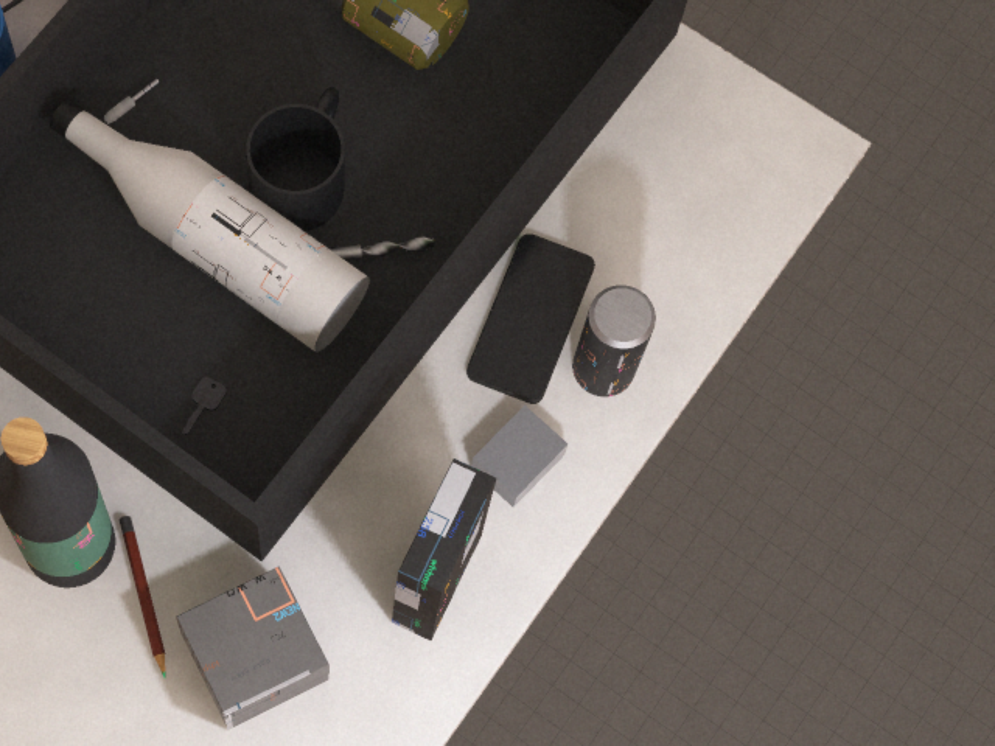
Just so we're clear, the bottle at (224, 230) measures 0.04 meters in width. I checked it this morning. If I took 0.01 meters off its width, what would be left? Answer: 0.03 meters
